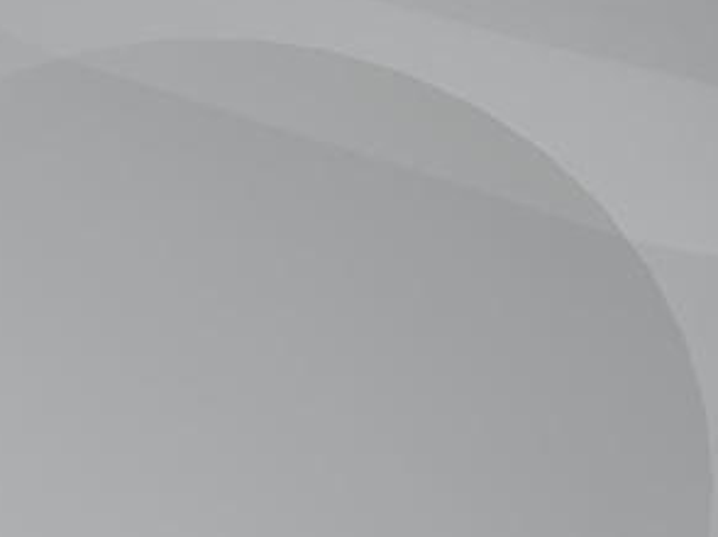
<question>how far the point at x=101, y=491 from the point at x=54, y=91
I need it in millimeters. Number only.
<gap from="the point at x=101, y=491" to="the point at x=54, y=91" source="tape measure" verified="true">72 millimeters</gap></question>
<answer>72</answer>
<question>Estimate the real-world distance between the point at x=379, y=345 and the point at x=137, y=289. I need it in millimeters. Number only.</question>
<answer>39</answer>
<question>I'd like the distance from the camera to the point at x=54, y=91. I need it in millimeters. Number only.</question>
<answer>584</answer>
